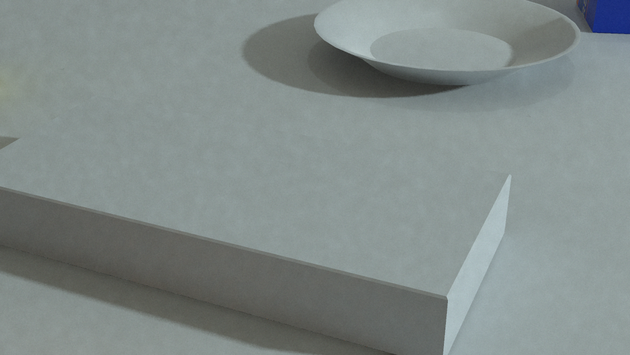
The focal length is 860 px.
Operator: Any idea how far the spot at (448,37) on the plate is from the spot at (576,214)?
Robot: Around 0.234 m.
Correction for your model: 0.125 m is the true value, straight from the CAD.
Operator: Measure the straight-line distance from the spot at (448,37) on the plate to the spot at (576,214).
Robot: 0.125 m.
